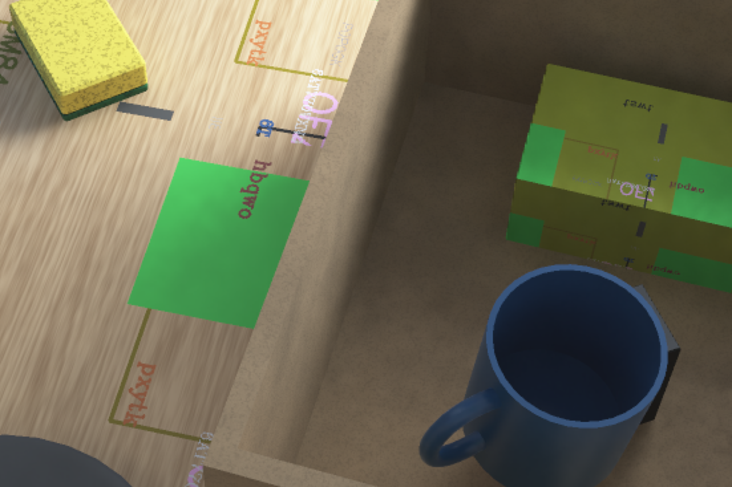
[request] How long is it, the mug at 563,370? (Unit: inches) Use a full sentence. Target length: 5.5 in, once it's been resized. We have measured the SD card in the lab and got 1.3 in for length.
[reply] The span of the mug at 563,370 along its longest direction is 4.6 in.
